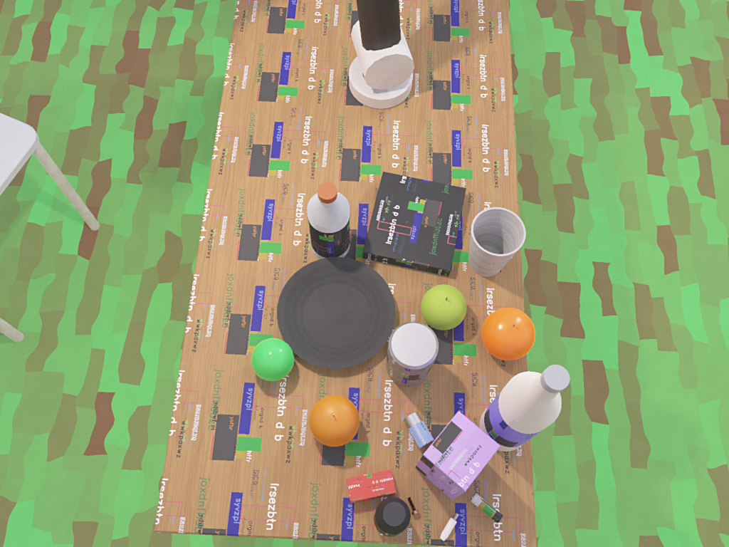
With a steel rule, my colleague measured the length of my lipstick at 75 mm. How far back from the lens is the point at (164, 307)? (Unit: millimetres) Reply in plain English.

Its depth is about 1928 mm.

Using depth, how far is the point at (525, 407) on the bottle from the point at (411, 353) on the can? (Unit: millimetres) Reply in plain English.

The distance is about 198 mm.

